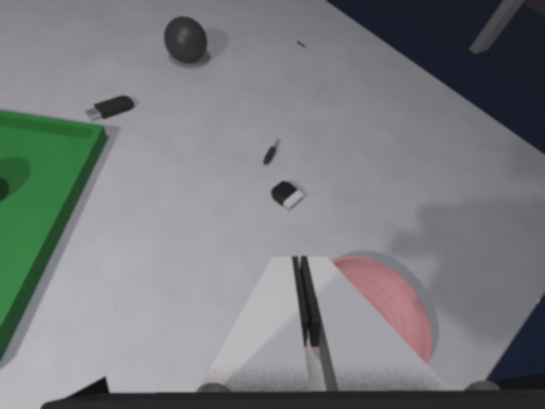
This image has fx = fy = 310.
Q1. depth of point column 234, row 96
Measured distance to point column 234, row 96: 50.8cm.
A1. 50.8cm

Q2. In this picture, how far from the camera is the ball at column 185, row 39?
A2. 48.3cm

